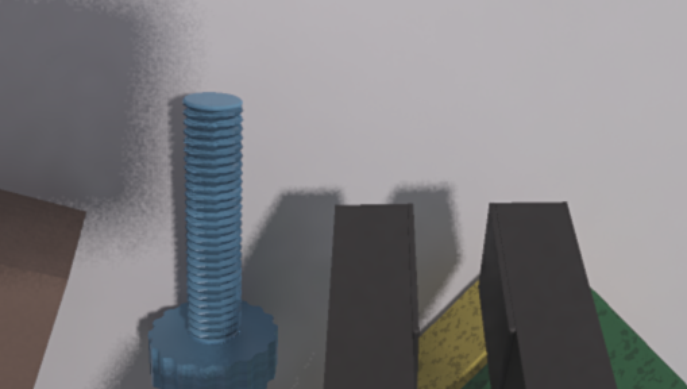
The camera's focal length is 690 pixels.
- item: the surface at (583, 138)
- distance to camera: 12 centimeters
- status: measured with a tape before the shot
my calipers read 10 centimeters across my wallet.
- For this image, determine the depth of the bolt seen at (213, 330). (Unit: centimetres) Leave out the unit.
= 10.3
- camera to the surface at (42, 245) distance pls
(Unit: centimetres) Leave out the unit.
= 9.2
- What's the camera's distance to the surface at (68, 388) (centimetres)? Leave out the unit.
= 11.7
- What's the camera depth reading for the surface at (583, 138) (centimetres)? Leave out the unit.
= 12
